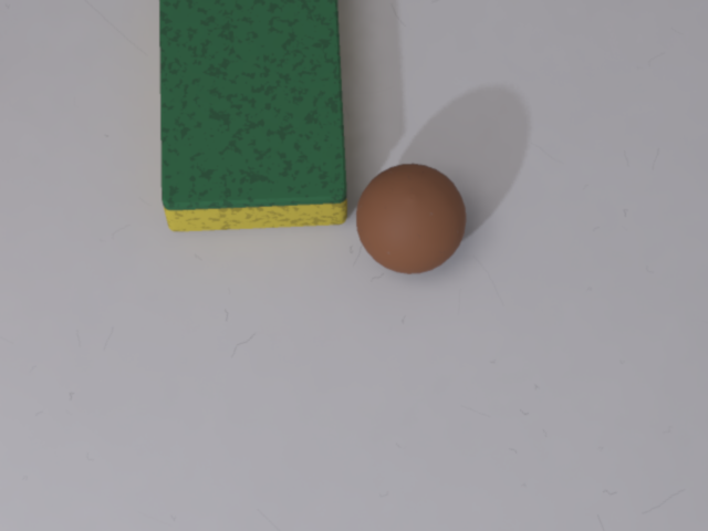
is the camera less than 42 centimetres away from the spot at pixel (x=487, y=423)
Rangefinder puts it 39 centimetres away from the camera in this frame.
Yes.

